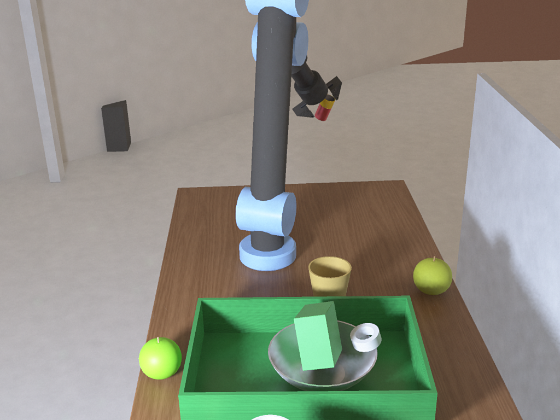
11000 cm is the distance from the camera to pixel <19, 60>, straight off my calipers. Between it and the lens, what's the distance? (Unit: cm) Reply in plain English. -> Roughly 343.4 cm. The 11000 cm figure must have the wrong number or unit.
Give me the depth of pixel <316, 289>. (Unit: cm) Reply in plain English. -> It's 135 cm away.
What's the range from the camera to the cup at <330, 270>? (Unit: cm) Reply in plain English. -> It's 139.9 cm away.
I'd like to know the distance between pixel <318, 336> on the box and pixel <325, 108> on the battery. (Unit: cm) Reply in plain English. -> Somewhere around 80.4 cm.
